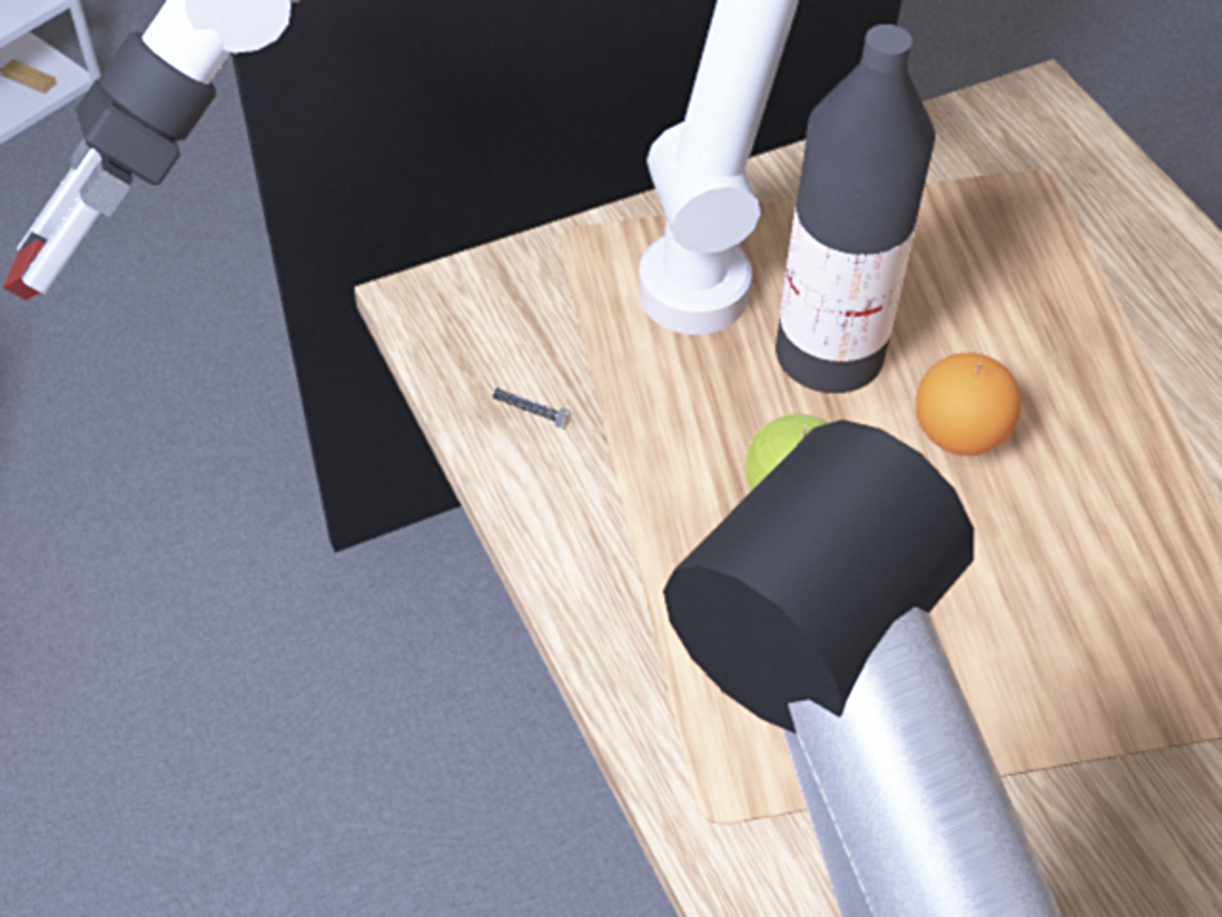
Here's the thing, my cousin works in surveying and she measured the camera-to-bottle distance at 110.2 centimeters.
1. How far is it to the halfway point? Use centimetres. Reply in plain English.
Going by the figure you gave, it's 55.1 centimeters.
